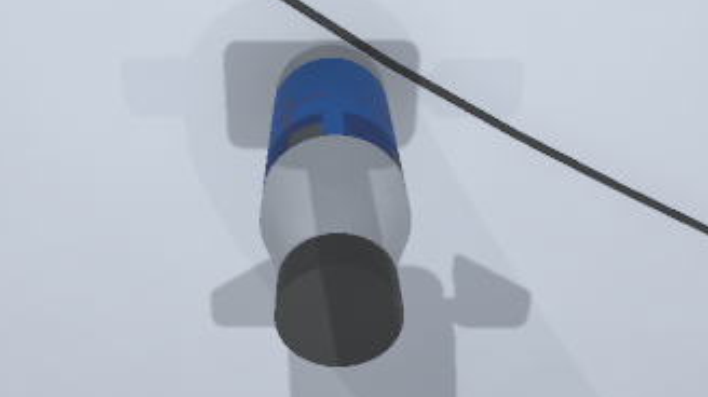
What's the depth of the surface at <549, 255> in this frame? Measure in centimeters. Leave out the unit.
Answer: 32.7
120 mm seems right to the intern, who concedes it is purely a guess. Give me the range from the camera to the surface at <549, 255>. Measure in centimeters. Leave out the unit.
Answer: 32.7
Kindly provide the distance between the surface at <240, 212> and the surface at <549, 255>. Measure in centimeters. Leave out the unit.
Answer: 13.6
